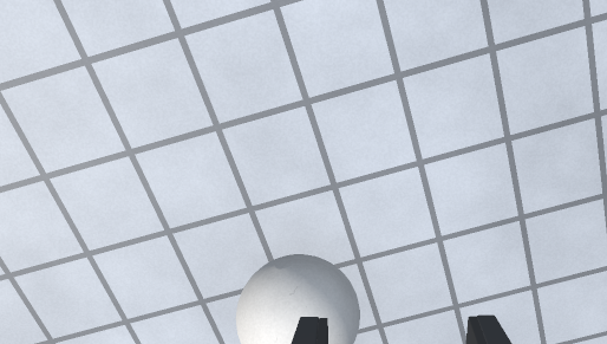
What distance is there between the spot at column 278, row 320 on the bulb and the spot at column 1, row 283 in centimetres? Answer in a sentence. Measured point to point, the spot at column 278, row 320 on the bulb and the spot at column 1, row 283 are 11.8 cm apart.
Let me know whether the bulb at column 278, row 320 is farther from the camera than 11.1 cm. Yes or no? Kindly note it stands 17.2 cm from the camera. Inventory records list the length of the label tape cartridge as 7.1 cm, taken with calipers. yes
